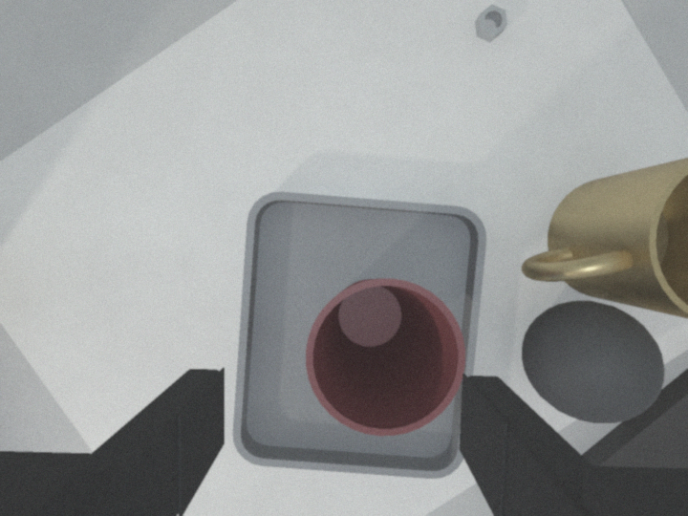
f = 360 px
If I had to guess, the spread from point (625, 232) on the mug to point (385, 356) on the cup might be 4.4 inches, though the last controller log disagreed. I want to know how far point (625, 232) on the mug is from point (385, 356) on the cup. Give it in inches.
About 5.4 inches
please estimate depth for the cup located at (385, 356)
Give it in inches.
About 8.4 inches
